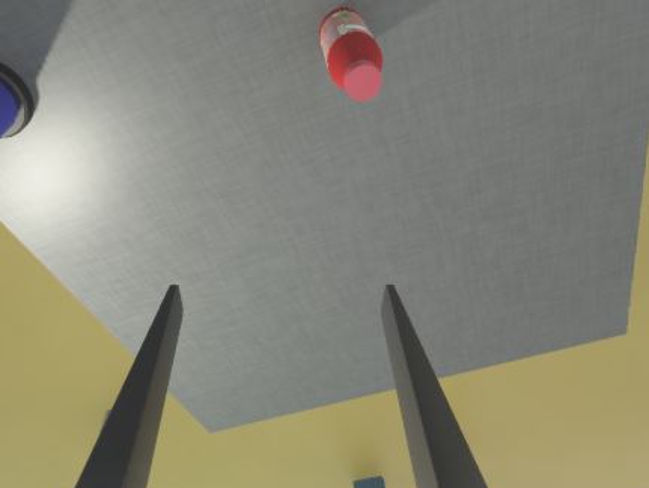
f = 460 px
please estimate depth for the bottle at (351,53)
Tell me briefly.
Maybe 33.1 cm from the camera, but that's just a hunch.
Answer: Maybe 39.6 cm.
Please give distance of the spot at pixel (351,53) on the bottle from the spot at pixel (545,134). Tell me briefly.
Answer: About 33.5 cm apart.
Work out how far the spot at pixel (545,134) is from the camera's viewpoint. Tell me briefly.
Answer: Around 60.9 cm.
